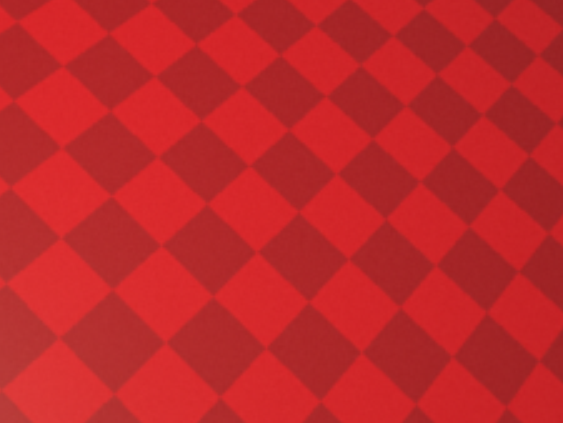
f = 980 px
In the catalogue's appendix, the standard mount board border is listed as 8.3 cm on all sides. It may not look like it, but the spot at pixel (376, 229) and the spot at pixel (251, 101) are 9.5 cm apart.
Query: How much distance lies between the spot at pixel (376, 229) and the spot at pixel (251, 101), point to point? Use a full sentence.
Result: As the crow flies, the spot at pixel (376, 229) to the spot at pixel (251, 101) is 9.5 cm.
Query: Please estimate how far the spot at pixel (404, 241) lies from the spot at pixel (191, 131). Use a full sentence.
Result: The spot at pixel (404, 241) and the spot at pixel (191, 131) are 12.5 cm apart.
